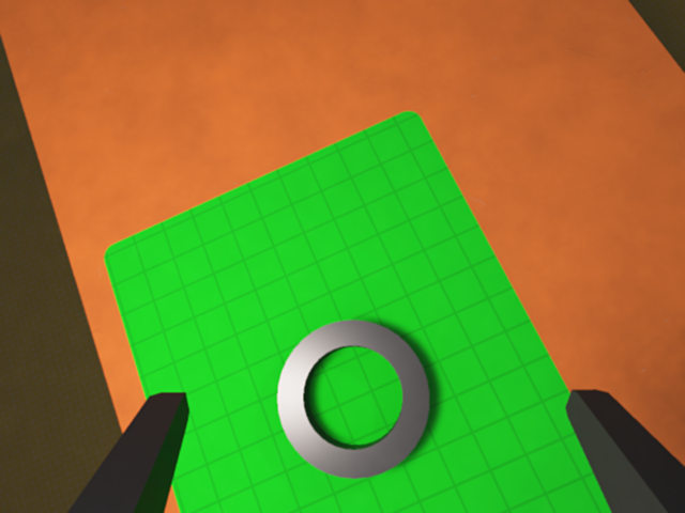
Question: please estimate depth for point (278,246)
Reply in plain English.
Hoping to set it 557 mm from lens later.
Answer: Its depth is about 421 mm.

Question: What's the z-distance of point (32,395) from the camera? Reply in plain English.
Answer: Point (32,395) sits about 1109 mm away.

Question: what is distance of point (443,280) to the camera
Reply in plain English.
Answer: Looks like 397 mm.

